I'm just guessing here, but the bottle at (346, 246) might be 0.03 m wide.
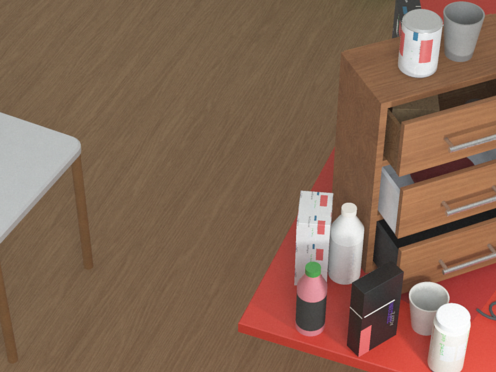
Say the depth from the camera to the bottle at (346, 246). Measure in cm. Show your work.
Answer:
Real size ~ 6.4 cm
Opposite edges: (330, 242), (362, 244)
Size in pixels = sqrt((362 - 330)**2 + (244 - 242)**2) = 32 px
Focal length ~ 1280 px
Distance from the camera = focal length * real size / size in pixels = 1280 * 6.4 / 32 = 256.0 cm
